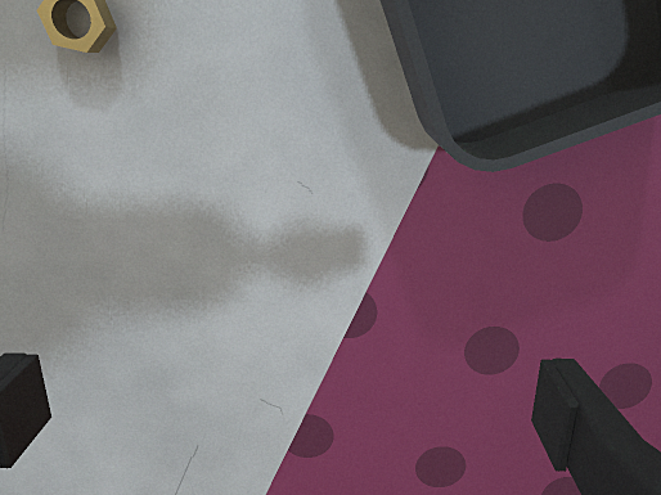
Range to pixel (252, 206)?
18 cm
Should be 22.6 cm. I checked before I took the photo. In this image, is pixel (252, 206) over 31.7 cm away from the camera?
nope
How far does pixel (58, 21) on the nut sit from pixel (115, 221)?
7.7 cm
